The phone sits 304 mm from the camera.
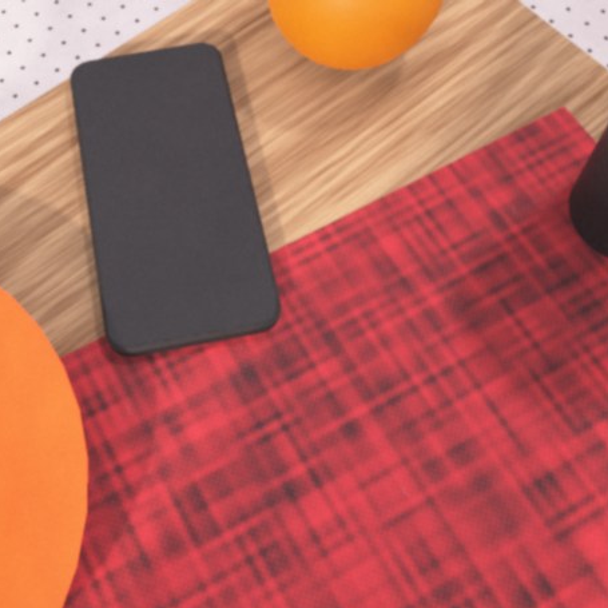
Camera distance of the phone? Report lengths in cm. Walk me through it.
Depth = 30.4 cm (given)
So the depth is 30.4 cm.
